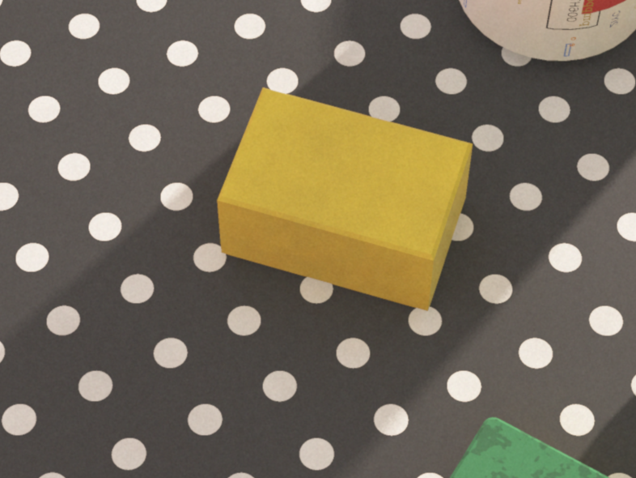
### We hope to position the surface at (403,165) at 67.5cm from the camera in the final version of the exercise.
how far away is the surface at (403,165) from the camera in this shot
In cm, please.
58.2

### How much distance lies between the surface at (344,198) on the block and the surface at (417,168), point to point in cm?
2.4

